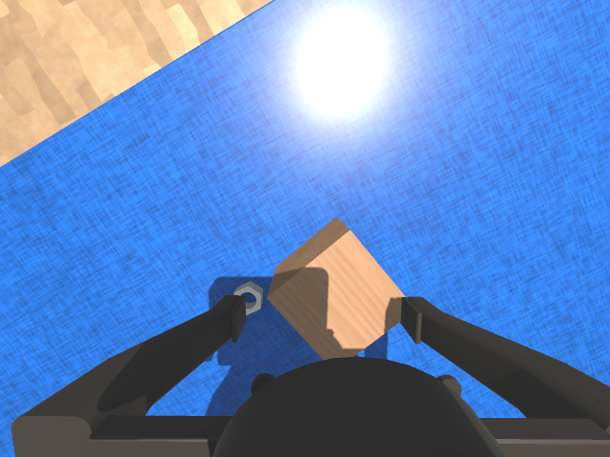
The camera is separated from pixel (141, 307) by 20.8 cm.
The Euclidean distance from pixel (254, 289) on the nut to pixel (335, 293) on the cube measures 7.2 cm.
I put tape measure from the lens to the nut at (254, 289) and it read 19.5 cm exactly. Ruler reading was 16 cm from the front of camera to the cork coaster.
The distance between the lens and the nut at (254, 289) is 19.5 cm.
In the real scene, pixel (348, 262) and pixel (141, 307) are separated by 16.3 cm, point to point.
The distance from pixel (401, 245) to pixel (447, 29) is 14.4 cm.
